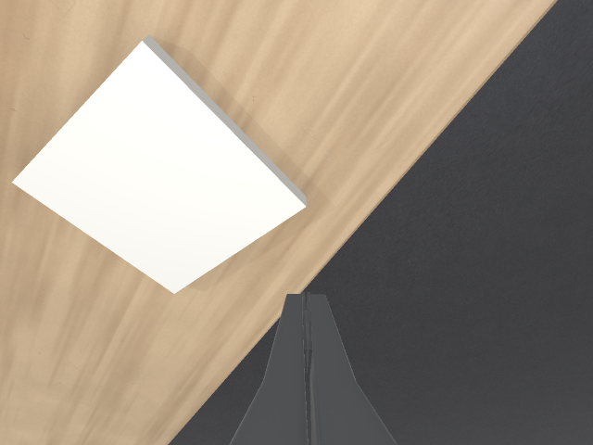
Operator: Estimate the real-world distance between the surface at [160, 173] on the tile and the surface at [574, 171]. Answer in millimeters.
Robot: 1101
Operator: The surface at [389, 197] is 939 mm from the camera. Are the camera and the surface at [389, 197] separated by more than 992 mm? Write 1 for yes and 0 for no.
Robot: 0
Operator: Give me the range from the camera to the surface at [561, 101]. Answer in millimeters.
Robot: 798
